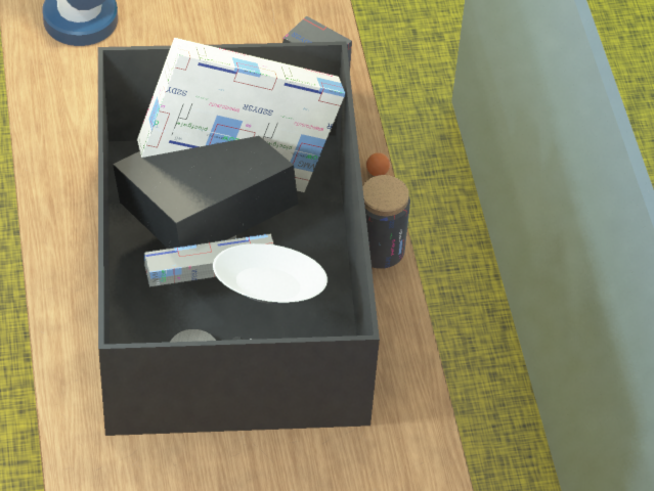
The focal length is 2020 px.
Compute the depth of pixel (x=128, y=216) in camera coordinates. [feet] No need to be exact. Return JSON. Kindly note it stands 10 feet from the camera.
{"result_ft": 10}
